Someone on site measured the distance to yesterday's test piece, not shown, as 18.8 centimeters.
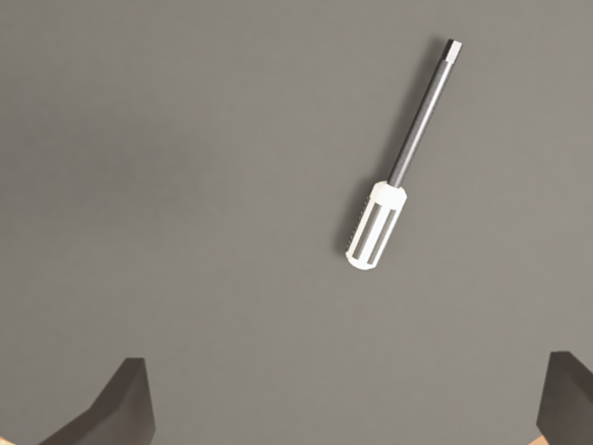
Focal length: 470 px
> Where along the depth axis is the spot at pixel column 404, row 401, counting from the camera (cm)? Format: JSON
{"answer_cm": 31.9}
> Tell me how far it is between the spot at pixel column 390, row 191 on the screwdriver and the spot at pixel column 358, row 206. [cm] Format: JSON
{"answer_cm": 2.6}
